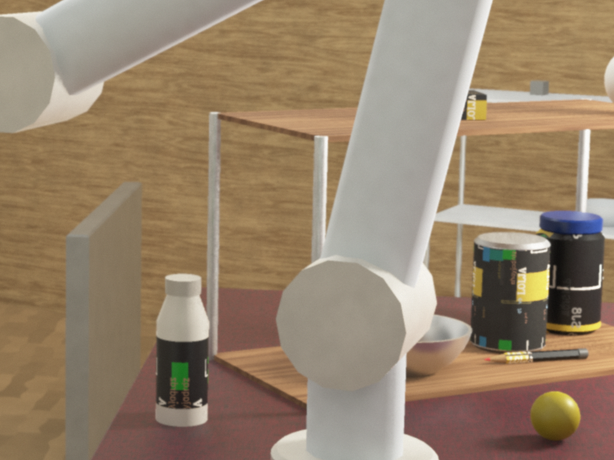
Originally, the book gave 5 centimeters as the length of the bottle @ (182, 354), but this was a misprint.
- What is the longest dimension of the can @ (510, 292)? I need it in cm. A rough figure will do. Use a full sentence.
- The span of the can @ (510, 292) along its longest direction is 12 centimeters.
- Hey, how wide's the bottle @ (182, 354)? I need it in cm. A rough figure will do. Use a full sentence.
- The physical width of the bottle @ (182, 354) comes out to 4 centimeters.
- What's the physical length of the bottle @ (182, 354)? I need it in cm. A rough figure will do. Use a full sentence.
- Along its longest axis, the bottle @ (182, 354) measures 13 centimeters.
